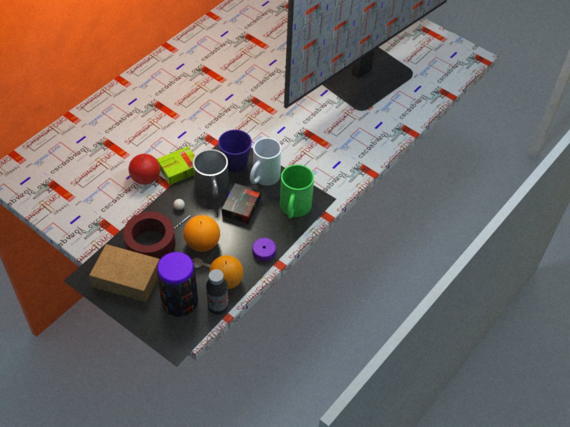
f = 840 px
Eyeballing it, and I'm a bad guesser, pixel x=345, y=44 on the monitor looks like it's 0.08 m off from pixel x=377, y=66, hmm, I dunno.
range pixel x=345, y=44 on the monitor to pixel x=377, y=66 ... 0.24 m
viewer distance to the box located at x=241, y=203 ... 1.96 m
